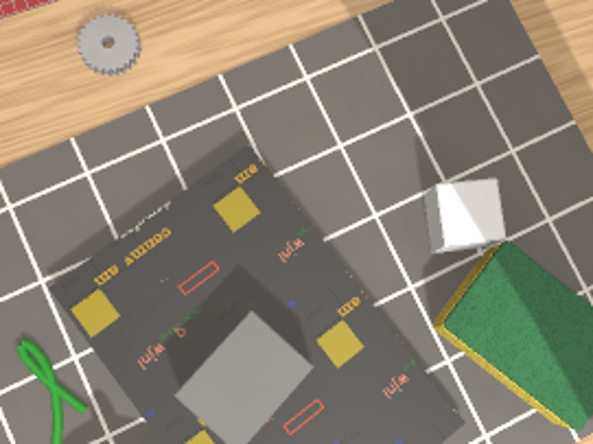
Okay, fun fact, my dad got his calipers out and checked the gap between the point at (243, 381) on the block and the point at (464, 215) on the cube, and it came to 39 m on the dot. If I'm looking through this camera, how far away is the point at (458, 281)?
About 0.455 m.
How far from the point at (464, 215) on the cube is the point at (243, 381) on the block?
I think there's been a mix-up: it looks like 0.164 m, not 39 m.
